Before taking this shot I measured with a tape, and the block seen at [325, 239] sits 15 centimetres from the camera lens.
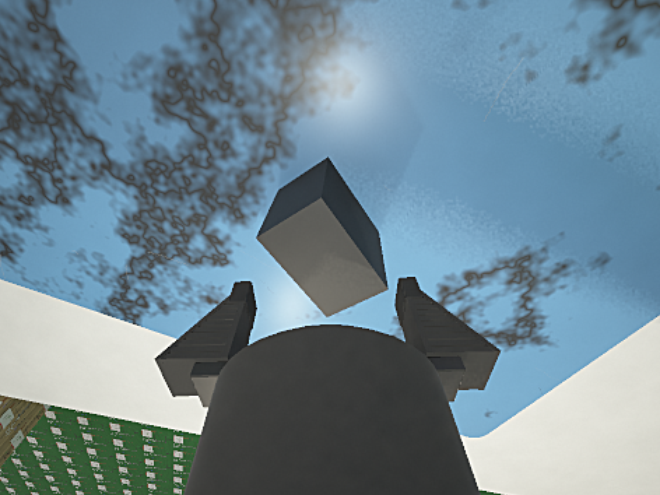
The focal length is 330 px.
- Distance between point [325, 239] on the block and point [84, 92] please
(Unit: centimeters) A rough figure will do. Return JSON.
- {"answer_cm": 16}
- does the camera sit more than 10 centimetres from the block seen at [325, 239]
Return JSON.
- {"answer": true}
